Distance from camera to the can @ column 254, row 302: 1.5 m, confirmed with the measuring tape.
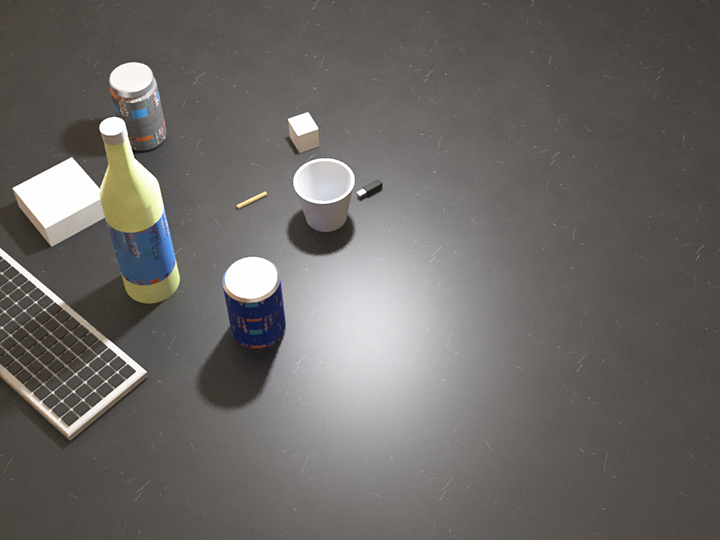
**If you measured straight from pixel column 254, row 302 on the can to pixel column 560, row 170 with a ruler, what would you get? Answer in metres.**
Straight line: 0.55 m.

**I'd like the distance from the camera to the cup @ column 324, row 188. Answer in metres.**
The depth is 1.73 m.

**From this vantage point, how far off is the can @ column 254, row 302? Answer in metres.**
It's 1.5 m.

